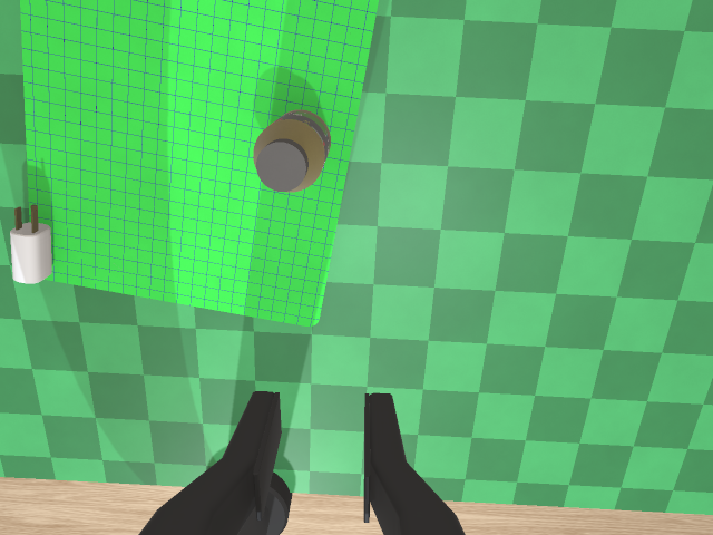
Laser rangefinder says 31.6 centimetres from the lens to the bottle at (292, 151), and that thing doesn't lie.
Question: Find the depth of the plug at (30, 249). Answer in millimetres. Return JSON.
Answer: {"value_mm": 421}

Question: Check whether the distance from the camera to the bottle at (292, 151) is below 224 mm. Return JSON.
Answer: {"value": false}

